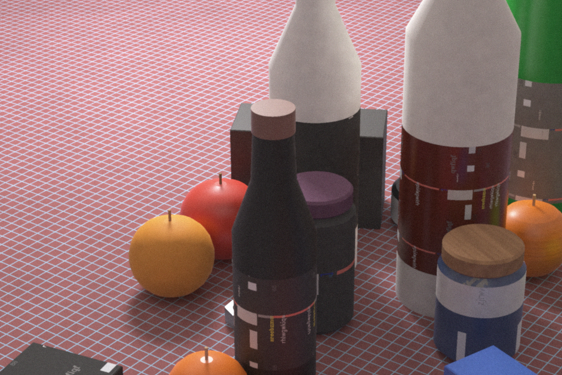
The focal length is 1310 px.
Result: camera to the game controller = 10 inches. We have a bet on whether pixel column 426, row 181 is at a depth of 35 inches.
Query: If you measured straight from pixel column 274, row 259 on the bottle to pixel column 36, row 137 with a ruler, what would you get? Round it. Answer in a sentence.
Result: My estimate is 22 inches.
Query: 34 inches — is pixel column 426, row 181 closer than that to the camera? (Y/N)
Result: N
